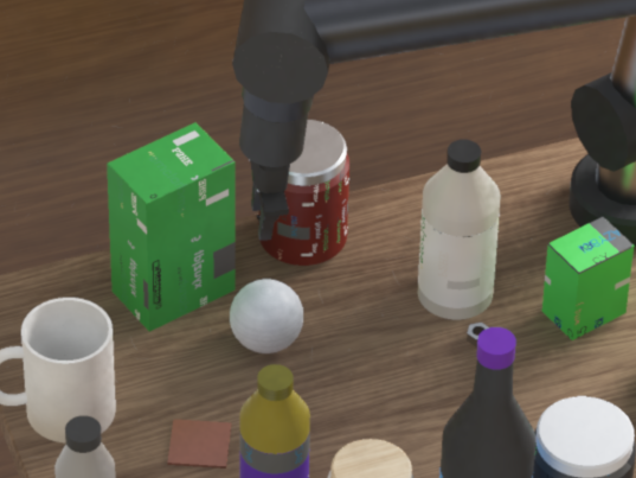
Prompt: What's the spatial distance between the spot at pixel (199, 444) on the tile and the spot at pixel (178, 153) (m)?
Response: It's about 0.26 metres.

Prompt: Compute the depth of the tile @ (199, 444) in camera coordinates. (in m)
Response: Its depth is about 2.95 metres.

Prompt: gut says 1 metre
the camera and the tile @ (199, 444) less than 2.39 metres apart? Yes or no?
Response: No

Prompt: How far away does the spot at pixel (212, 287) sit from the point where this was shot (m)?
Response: 3.07 metres from the camera.

